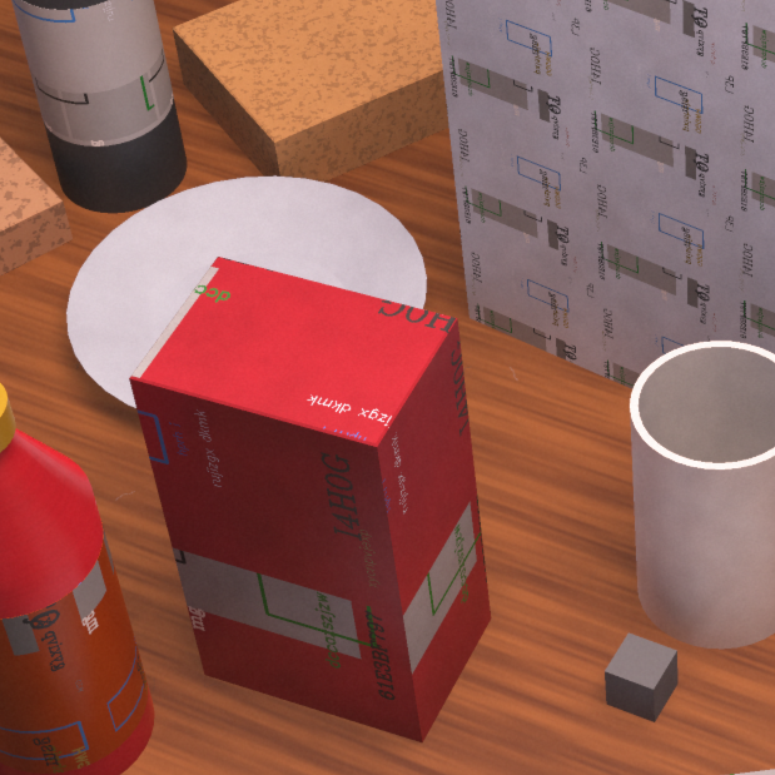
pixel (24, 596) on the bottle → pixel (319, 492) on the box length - 10.7 cm
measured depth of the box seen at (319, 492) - 85.4 cm
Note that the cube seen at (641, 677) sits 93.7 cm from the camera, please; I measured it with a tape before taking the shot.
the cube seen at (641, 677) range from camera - 93.7 cm
